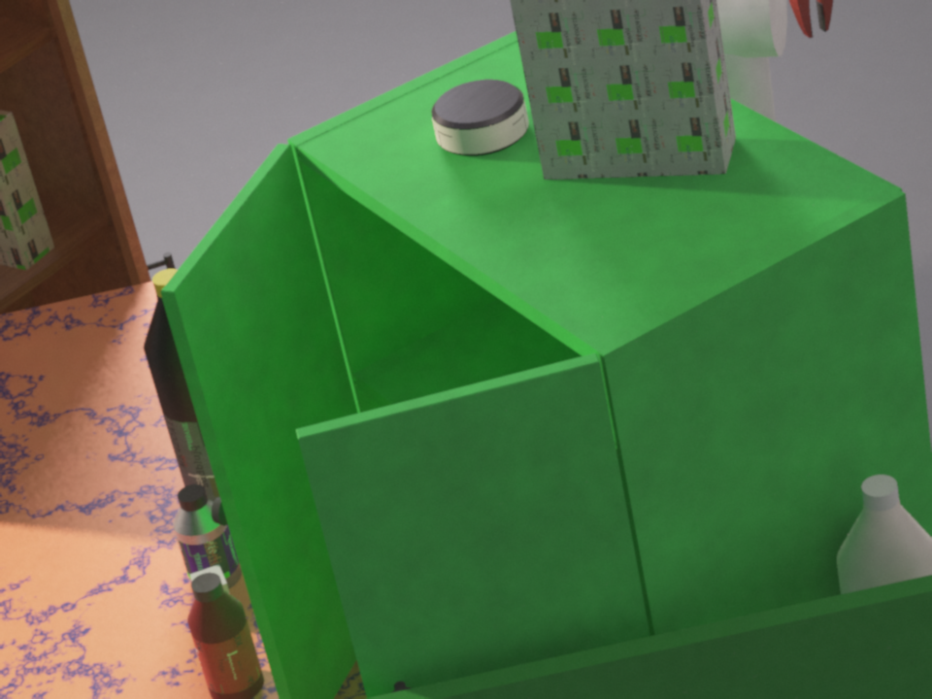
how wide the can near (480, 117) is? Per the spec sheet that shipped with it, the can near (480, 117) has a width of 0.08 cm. That 0.08 cm doesn't fit this picture. I'd estimate 0.08 meters.
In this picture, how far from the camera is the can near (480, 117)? 2.38 meters
